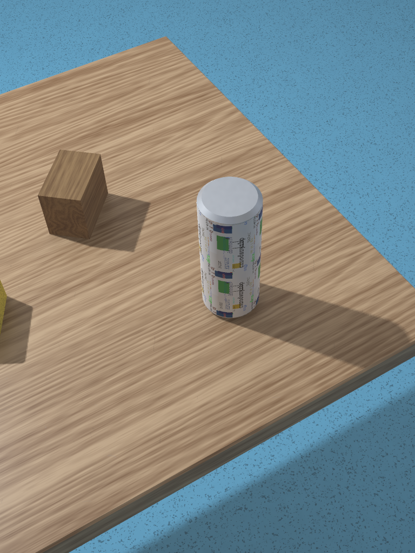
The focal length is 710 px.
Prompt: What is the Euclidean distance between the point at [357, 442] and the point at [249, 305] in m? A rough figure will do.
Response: 0.82 m

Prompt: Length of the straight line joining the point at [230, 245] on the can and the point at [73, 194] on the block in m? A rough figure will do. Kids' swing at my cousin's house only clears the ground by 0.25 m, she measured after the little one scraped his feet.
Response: 0.19 m

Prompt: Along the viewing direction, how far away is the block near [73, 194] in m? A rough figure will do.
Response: 0.68 m

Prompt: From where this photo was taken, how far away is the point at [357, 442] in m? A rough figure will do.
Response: 1.37 m

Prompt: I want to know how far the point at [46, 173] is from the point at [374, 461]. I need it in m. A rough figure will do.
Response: 0.88 m

